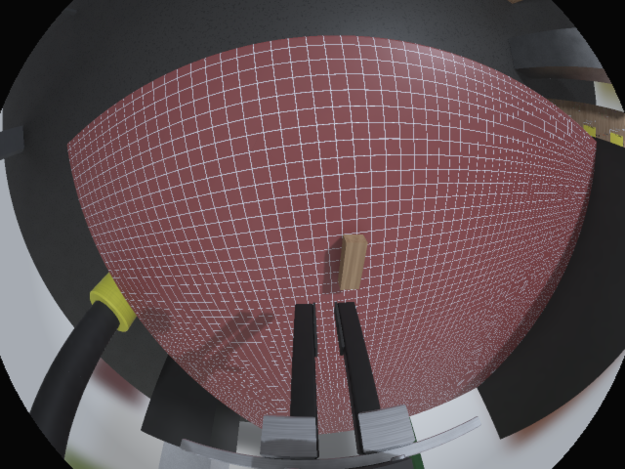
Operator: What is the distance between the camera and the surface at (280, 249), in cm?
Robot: 18.5 cm
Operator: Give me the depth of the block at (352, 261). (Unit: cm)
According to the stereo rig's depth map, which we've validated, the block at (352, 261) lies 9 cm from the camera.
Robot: 9 cm
